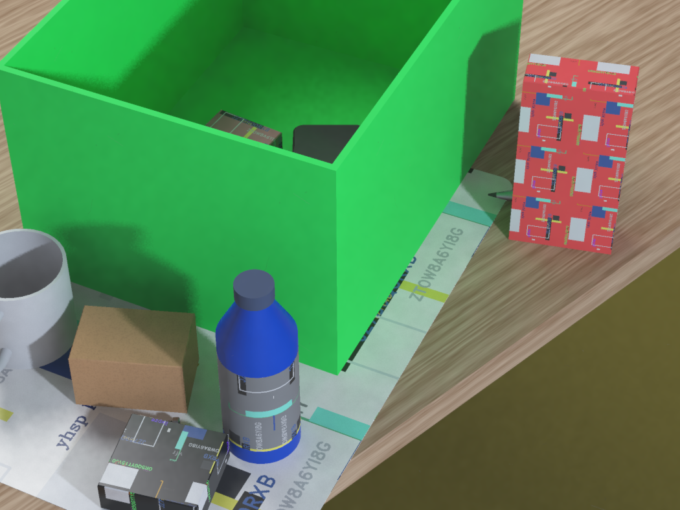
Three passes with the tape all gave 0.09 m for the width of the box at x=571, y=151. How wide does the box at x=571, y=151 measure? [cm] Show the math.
Physical size = 9.0 cm (as stated)
There's nothing to calculate: the width is 9.0 cm.
